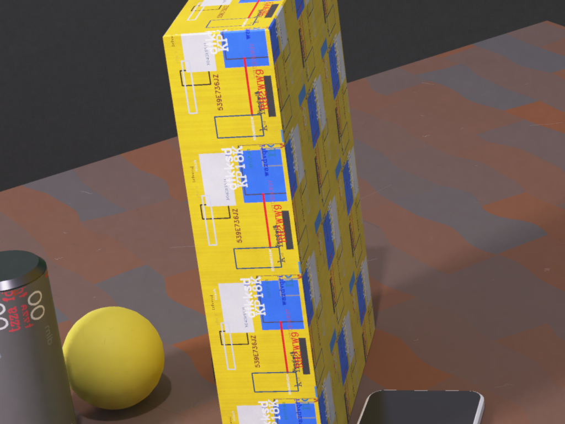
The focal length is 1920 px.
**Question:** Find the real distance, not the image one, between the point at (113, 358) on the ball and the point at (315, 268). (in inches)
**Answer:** 7 in.

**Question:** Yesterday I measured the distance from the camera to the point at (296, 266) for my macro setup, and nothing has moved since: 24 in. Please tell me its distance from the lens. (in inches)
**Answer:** 24 in.

